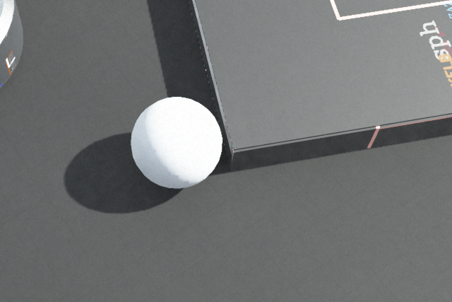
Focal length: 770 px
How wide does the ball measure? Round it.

It's about 0.04 m across.

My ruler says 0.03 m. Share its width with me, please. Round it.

0.03 m wide.

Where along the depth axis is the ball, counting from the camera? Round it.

That's 0.25 m.

